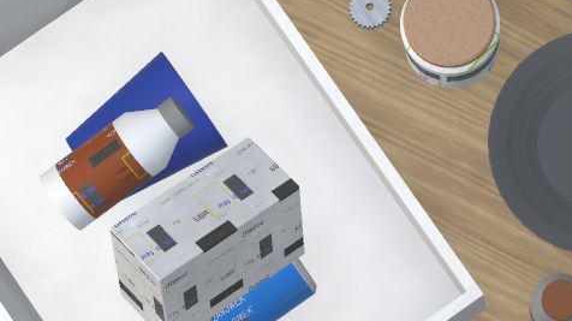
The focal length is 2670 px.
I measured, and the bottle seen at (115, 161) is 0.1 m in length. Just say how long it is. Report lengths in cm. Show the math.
True size = 10.0 cm (as stated)
Answer: 10.0 cm
